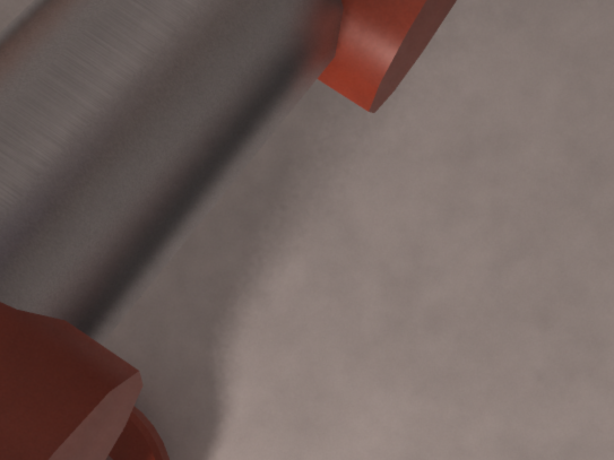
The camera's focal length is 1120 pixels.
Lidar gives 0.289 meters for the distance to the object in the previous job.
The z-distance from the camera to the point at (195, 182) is 0.316 meters.
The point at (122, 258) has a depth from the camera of 0.299 meters.
